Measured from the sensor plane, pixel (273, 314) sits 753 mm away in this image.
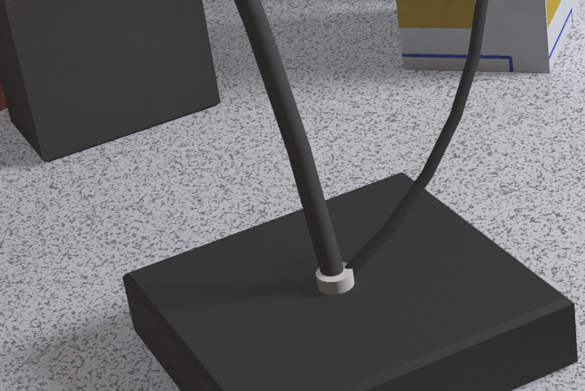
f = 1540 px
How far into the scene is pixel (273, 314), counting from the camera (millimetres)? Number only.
753
